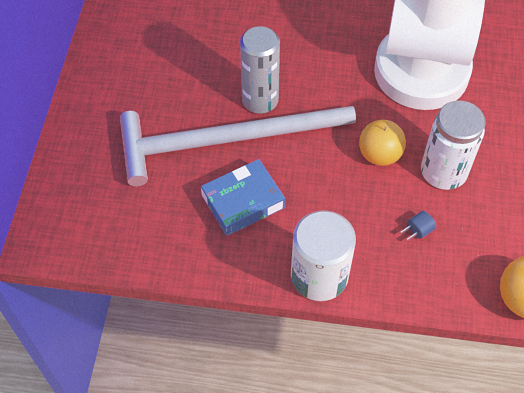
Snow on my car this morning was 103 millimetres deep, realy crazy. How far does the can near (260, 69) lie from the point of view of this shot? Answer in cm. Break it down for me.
True size ~ 5.1 cm
Edge pixels: (241, 69), (278, 69)
Apparent size = 278 - 241 = 37 px
Focal length ~ 850 px
Distance = focal length * true size / apparent size = 850 * 5.1 / 37 = 117.2 cm
